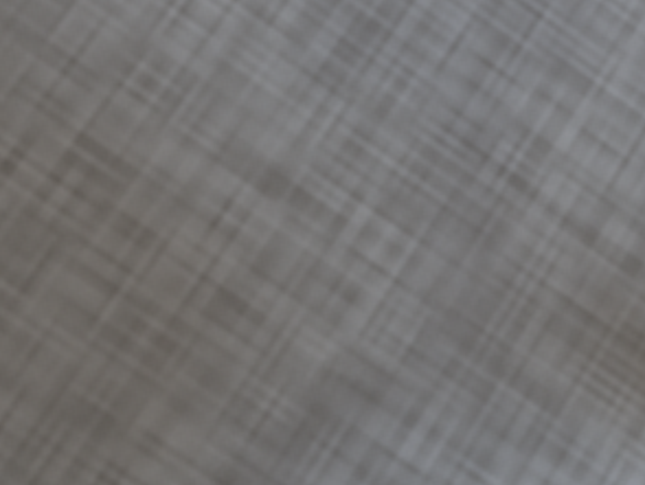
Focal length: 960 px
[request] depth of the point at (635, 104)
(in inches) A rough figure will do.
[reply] 6 in from the camera.
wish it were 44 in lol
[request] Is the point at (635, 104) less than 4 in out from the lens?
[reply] Nope.
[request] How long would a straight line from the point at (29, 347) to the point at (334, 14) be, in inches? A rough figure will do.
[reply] 3 in or so.
